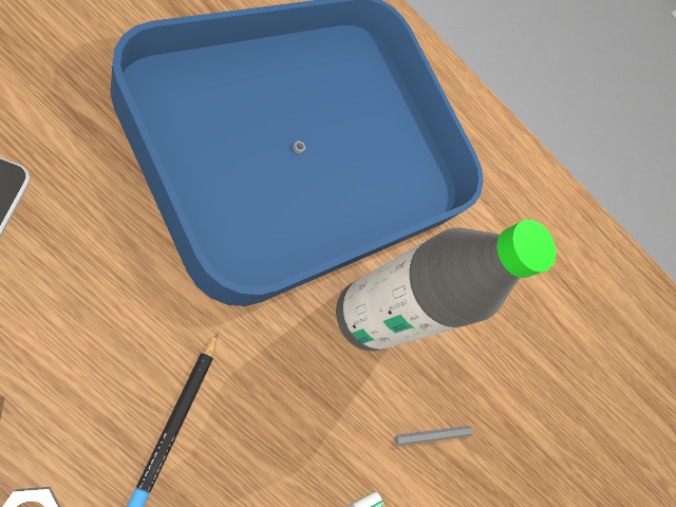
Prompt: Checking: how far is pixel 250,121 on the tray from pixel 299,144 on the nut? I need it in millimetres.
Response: about 46 mm

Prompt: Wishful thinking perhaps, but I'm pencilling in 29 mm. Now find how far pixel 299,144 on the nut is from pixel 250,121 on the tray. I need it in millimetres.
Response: about 46 mm

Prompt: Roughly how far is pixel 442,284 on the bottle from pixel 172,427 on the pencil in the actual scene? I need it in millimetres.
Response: about 206 mm

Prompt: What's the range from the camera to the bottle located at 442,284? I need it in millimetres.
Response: about 327 mm

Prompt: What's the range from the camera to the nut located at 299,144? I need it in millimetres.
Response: about 481 mm

